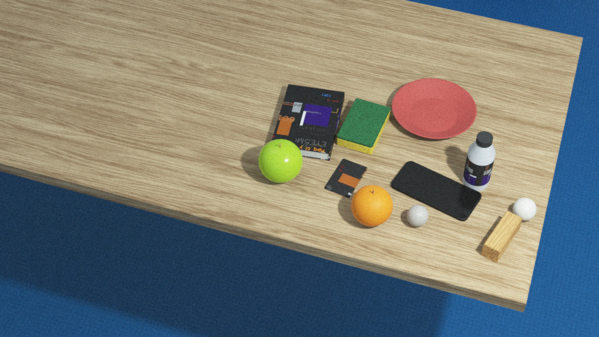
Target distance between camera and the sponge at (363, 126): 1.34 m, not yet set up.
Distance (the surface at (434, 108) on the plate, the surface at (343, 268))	0.66 m
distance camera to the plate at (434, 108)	2.02 m
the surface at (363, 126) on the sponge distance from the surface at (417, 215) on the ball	0.25 m
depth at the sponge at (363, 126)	1.95 m
